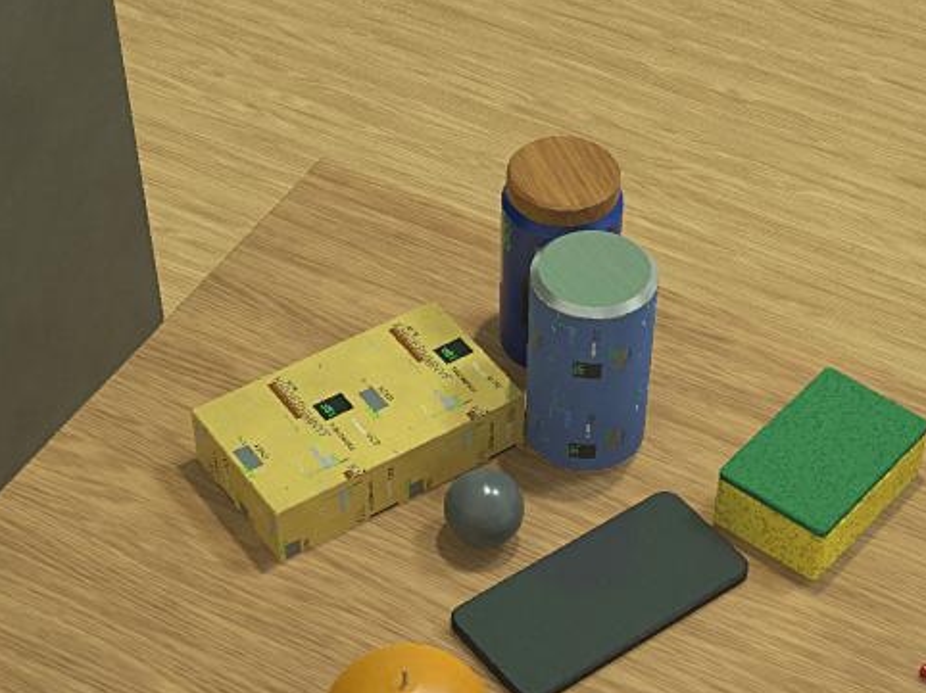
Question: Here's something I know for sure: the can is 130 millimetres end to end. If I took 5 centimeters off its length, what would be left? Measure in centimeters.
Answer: 8

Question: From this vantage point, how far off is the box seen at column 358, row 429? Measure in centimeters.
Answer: 107.8

